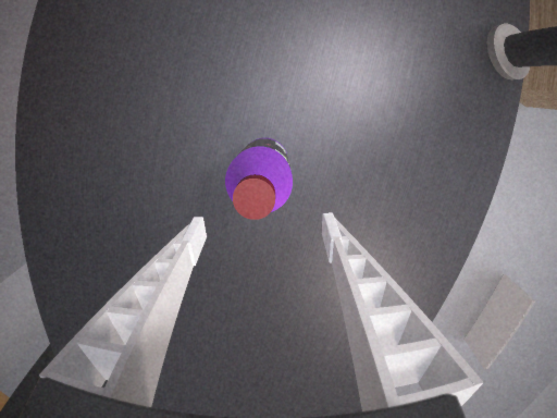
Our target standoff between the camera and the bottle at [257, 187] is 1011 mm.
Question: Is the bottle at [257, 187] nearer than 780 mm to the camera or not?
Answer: Yes

